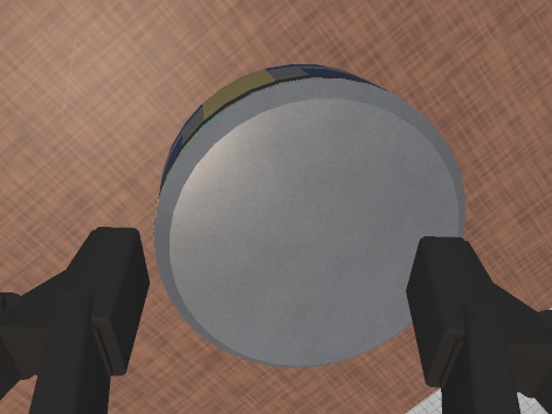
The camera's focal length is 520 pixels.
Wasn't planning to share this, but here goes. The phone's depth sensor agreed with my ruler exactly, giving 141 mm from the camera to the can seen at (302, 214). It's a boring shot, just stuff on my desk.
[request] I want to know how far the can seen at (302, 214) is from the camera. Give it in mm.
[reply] 141 mm.
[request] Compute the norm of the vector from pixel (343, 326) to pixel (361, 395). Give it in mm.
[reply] 76 mm.
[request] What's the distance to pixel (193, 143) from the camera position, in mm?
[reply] 132 mm.
